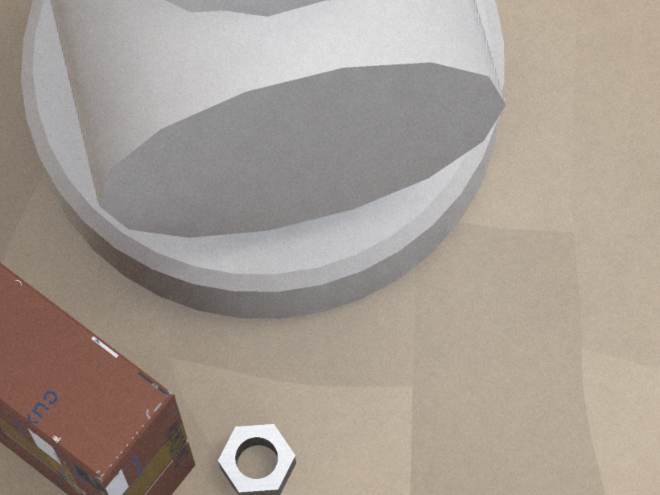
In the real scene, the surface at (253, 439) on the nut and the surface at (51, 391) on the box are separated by 8.9 centimeters, point to point.
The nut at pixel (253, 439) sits 73.7 centimeters from the camera.
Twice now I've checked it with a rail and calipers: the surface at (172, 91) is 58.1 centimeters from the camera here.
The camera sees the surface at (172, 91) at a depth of 58.1 centimeters.
